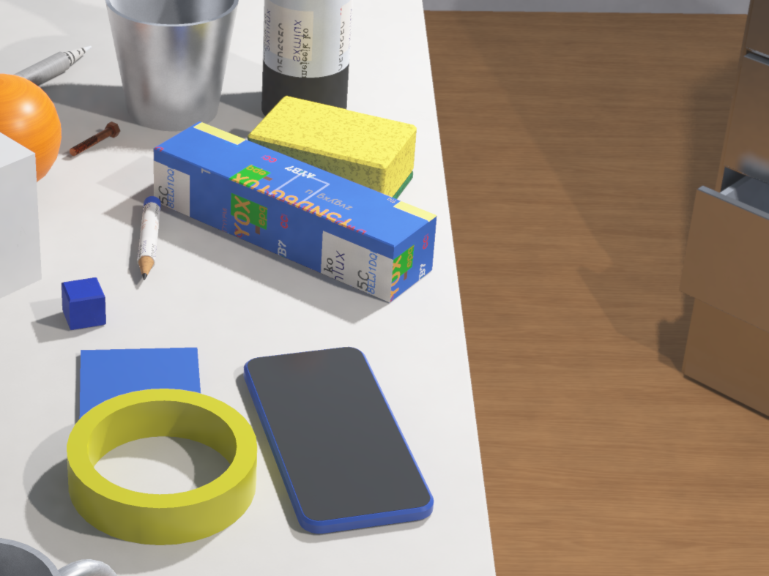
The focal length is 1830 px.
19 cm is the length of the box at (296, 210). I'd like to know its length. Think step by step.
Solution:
Real span ≈ 19.0 cm (your figure)
There's nothing to calculate: the length is 19.0 cm.
